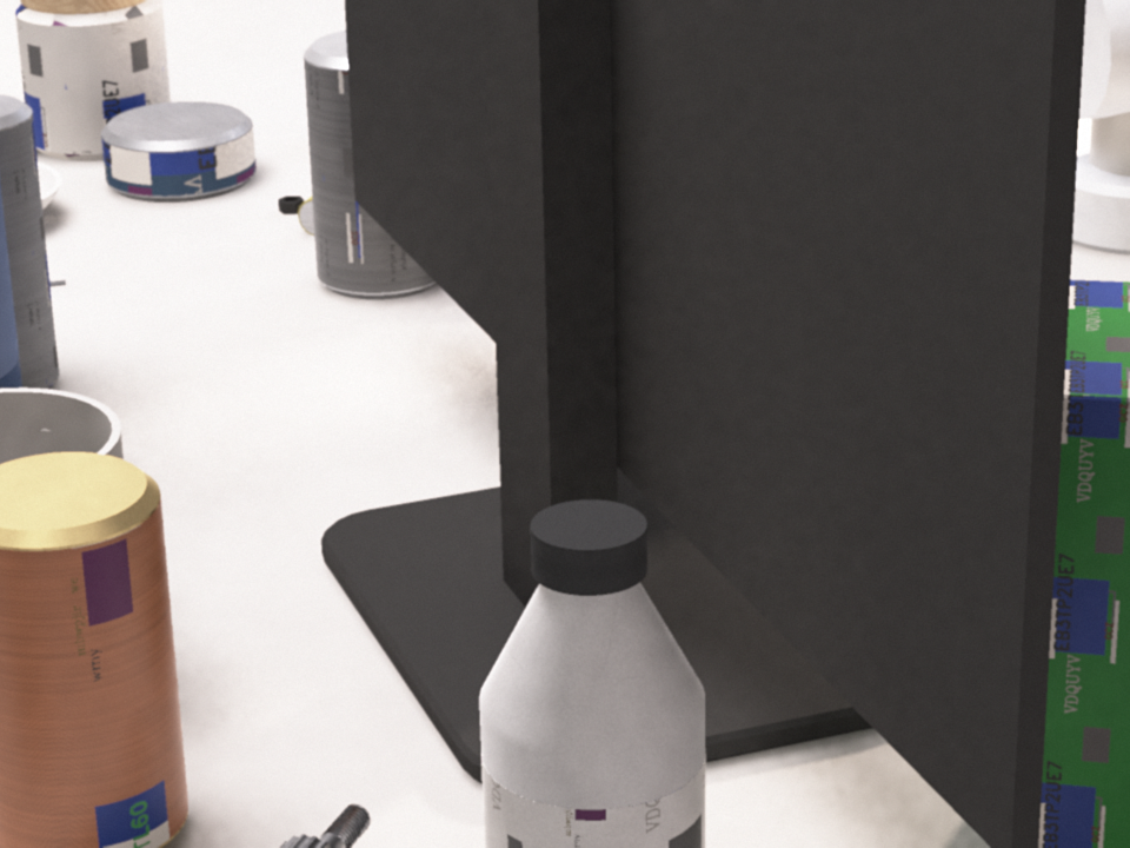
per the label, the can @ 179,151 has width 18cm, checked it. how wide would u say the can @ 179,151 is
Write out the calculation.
True span ≈ 18.0 cm (given)
No estimate is needed, so the answer is 18.0 cm.
